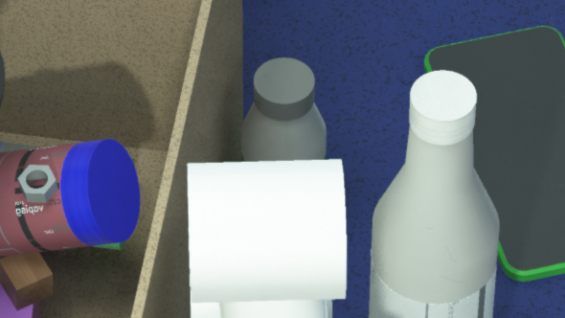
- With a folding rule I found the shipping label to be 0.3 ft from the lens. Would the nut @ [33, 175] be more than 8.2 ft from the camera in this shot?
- No.
